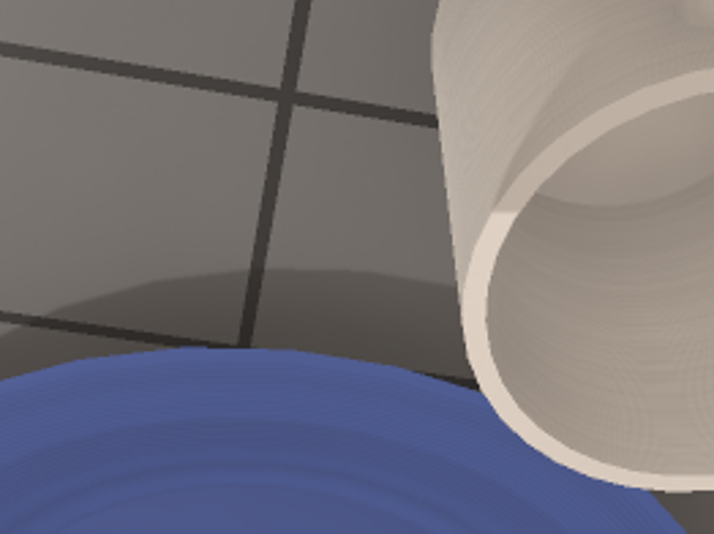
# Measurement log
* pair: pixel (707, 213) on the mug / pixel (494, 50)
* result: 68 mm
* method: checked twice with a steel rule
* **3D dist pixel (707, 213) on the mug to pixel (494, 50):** 68 mm
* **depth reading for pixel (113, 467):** 266 mm
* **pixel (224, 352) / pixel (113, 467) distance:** 47 mm
